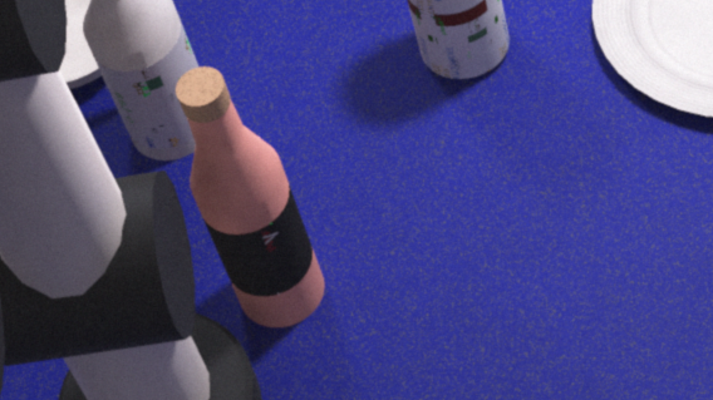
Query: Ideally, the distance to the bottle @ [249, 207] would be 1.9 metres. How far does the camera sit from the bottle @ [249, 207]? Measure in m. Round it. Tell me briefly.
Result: Estimated at 1.2 metres.
